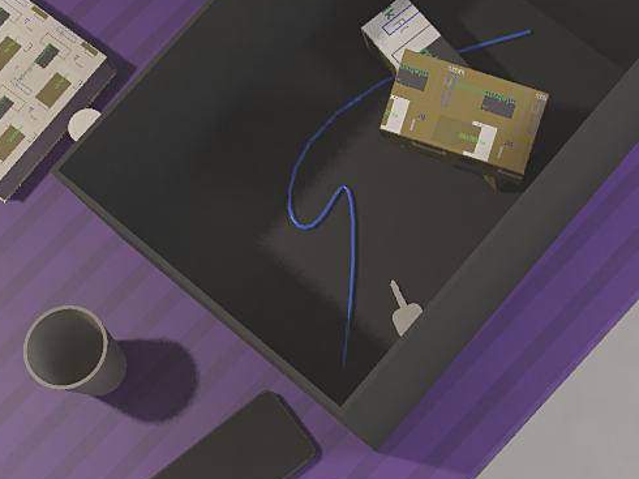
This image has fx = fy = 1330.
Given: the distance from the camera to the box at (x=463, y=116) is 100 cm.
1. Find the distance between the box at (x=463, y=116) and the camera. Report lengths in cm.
100
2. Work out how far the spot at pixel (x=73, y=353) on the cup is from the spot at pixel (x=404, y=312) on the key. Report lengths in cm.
27.6
